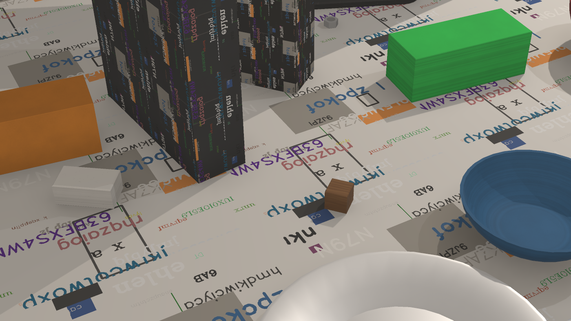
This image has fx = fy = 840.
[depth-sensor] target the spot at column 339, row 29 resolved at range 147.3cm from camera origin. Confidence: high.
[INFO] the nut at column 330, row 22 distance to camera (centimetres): 147.1
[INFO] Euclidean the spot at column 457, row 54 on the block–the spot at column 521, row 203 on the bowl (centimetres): 28.3
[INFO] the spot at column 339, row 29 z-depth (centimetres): 147.3
